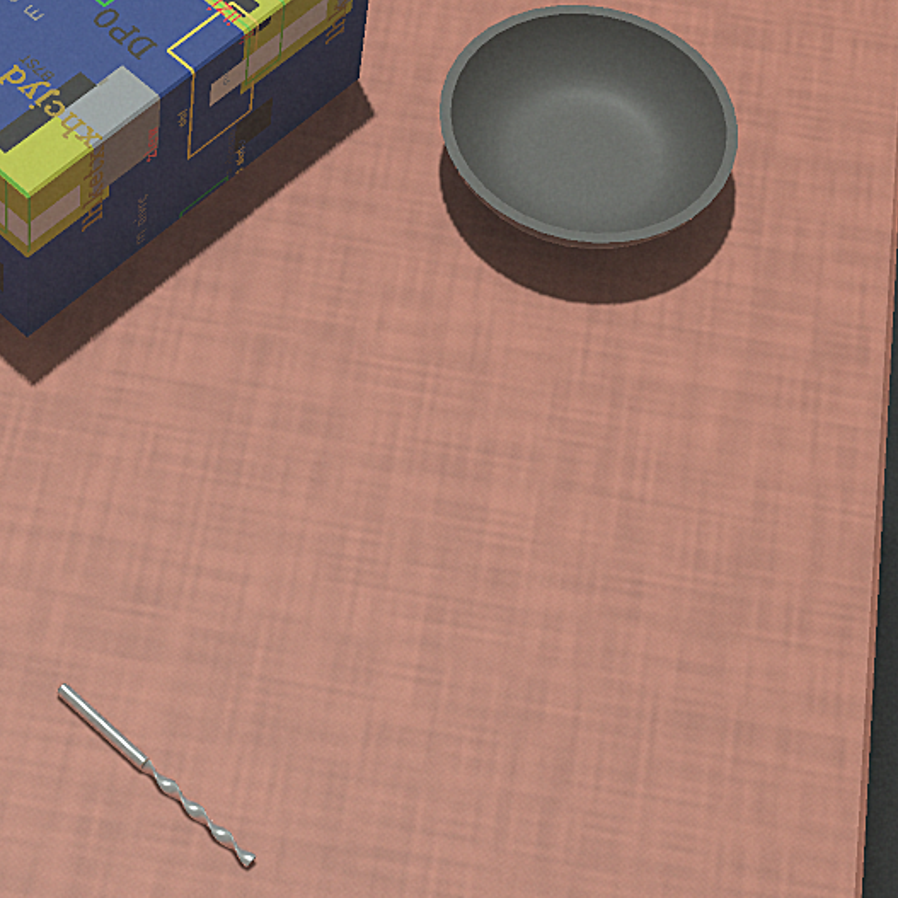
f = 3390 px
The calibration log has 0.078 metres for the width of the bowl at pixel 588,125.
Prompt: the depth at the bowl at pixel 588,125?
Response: 0.912 metres

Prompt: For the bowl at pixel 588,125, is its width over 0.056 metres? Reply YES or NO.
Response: YES

